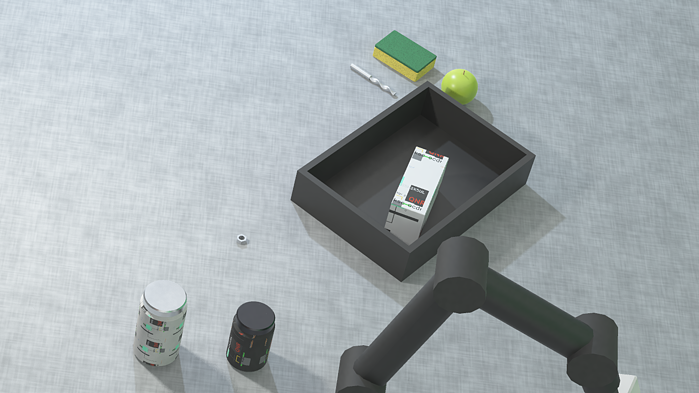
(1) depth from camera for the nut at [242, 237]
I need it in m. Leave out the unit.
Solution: 3.3
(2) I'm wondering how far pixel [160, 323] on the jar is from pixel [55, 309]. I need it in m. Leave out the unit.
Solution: 0.23
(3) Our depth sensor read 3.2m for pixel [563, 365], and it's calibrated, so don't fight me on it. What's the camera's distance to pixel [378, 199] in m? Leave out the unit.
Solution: 3.4
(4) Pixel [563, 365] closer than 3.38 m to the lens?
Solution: yep
